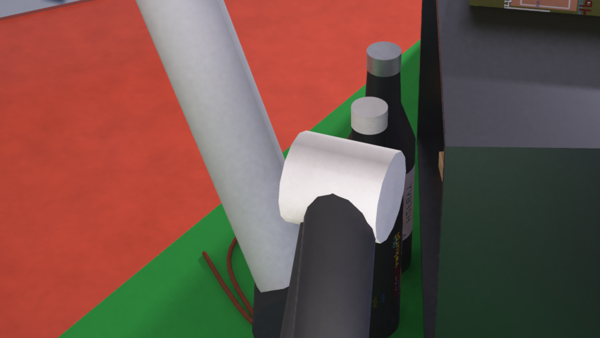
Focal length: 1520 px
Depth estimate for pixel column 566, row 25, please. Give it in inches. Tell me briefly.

Somewhere near 44.8 inches.

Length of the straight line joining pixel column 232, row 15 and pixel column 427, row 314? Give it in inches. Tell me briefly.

Somewhere around 79.8 inches.

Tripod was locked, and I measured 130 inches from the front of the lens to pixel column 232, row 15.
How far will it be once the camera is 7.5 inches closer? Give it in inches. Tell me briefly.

It works out to 122.5 inches.

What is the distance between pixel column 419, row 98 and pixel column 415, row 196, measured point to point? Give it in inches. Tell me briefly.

4.1 inches

